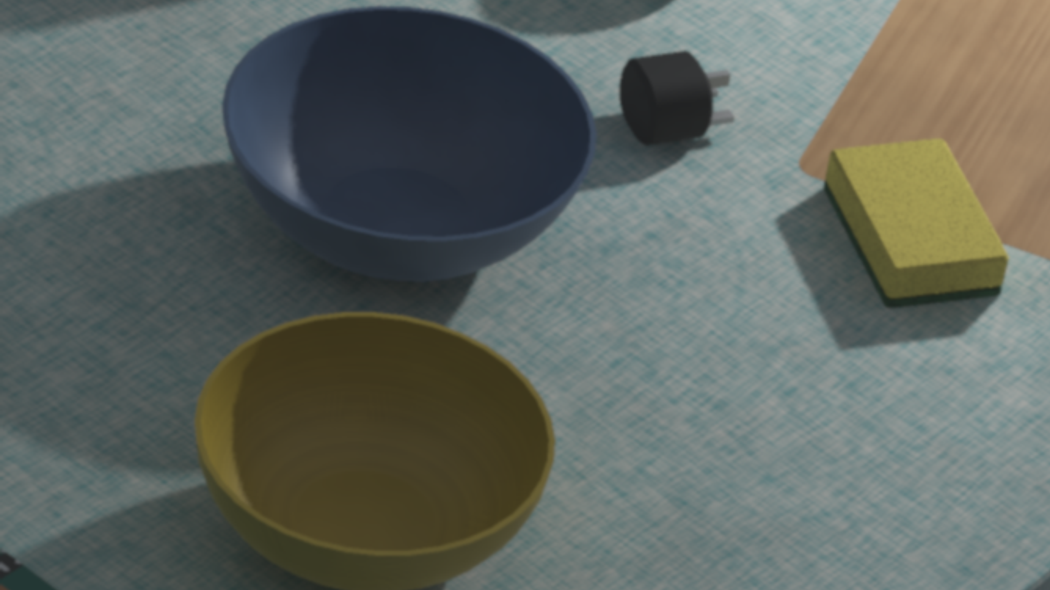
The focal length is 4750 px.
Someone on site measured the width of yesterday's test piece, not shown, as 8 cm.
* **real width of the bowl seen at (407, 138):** 18 cm
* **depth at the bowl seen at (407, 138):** 244 cm
